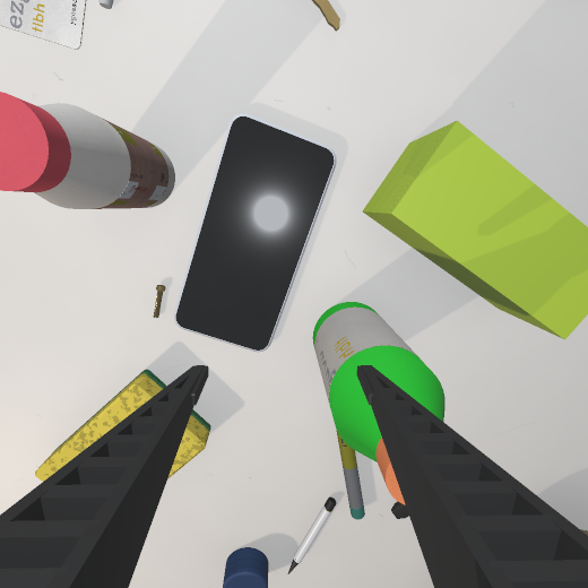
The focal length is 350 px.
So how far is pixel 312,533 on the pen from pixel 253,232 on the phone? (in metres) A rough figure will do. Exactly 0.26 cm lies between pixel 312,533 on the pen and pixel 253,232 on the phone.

Roughly 0.26 m. The 0.26 cm figure must have the wrong number or unit.

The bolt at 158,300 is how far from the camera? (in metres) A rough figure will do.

0.25 m

